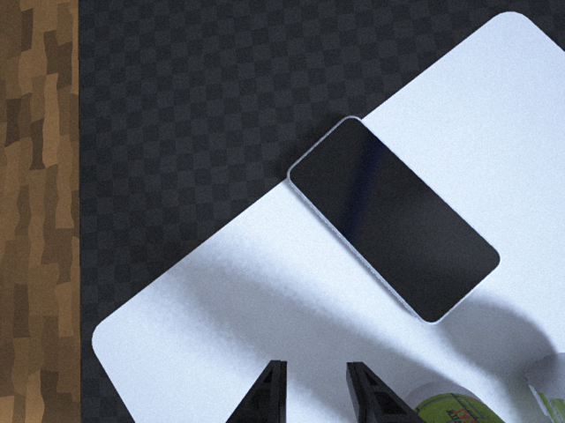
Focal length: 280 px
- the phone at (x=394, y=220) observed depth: 0.199 metres.
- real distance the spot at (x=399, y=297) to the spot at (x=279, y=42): 0.217 metres.
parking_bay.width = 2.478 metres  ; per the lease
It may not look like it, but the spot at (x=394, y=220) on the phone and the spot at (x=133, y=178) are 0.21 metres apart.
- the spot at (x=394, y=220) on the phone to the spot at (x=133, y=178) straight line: 0.21 metres.
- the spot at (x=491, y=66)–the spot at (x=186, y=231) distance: 0.267 metres.
